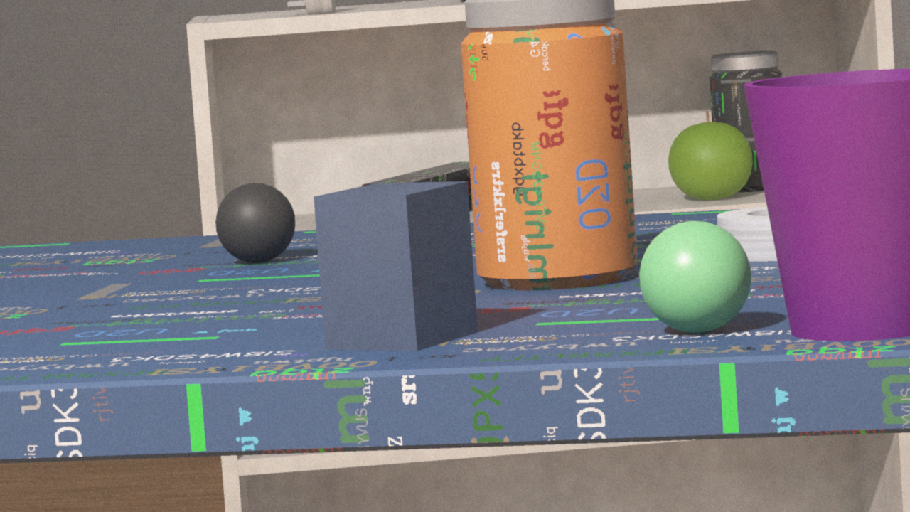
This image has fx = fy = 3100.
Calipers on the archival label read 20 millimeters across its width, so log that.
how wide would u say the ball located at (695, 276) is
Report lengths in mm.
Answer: 42 mm
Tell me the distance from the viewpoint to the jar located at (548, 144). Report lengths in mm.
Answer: 1339 mm
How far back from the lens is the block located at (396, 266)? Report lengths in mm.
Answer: 1193 mm
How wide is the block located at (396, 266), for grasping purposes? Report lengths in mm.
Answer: 62 mm
